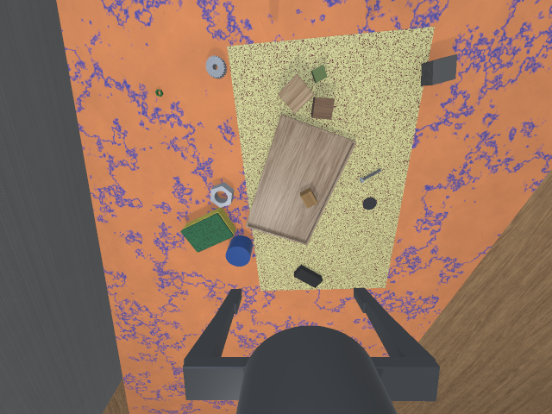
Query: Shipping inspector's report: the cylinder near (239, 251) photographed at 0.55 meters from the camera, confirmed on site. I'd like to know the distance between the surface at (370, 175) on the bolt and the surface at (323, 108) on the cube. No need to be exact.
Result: 0.18 meters
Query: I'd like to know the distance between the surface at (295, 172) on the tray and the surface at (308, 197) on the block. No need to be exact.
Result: 0.06 meters
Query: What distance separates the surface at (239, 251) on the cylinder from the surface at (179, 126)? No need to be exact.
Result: 0.31 meters
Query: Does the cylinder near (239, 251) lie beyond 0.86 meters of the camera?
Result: no
